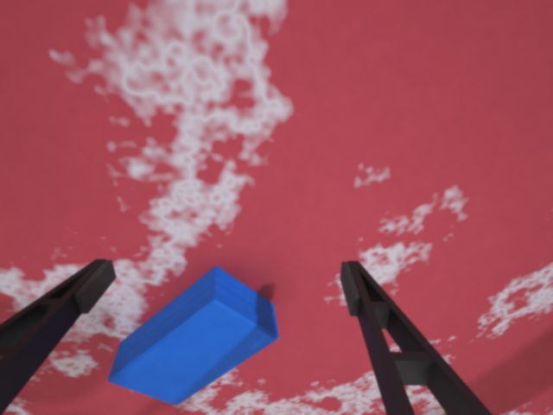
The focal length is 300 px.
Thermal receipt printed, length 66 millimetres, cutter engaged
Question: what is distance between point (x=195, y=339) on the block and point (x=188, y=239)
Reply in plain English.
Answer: The distance is about 46 millimetres.

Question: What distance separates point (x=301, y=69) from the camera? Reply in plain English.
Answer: About 105 millimetres from the camera.

